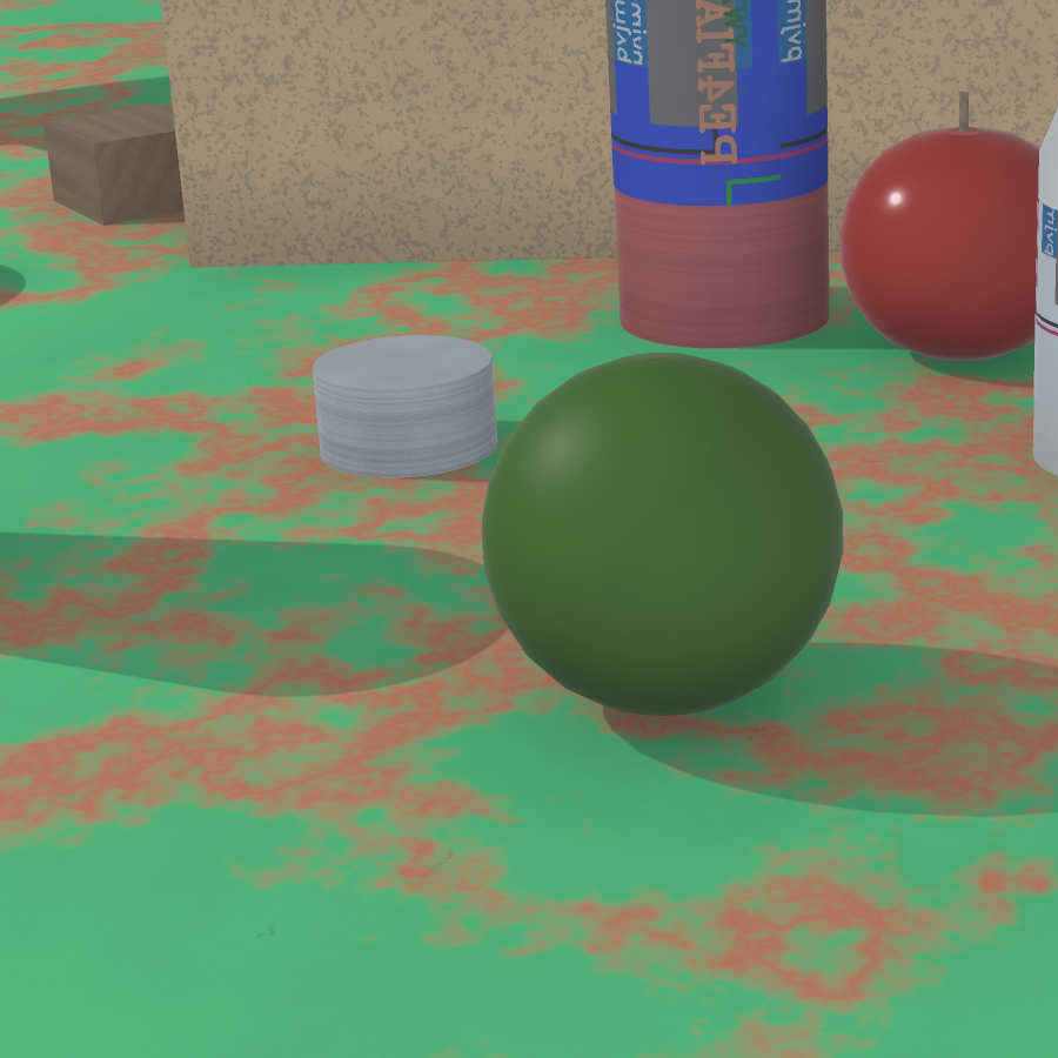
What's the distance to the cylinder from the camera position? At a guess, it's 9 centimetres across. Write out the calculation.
Physical span ~ 4.2 cm
Edge pixels: (317, 412), (494, 400)
Apparent span = sqrt((494 - 317)**2 + (412 - 400)**2) = 177 px
Focal length ~ 2430 px
Depth = focal length * physical span / apparent span = 2430 * 4.2 / 177 = 57.7 cm
